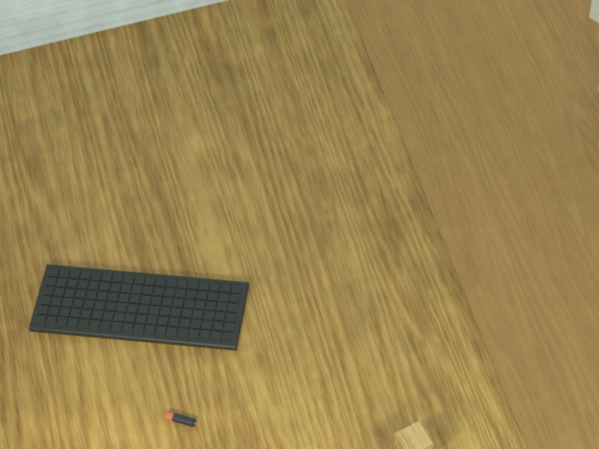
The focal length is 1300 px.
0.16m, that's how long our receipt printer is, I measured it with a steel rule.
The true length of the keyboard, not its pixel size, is 0.36m.
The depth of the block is 2.07m.
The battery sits 2.13m from the camera.
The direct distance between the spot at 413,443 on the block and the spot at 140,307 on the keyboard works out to 0.54m.
